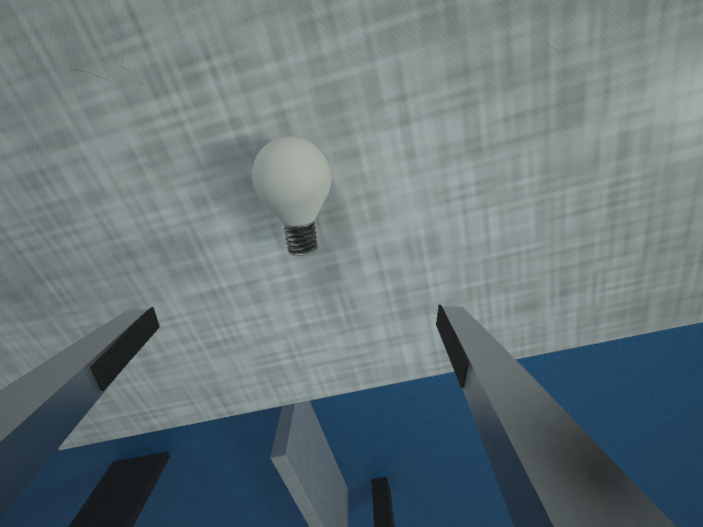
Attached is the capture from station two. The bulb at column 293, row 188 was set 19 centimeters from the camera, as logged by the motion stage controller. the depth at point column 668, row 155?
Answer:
roughly 23.2 centimeters
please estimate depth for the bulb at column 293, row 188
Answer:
19 centimeters
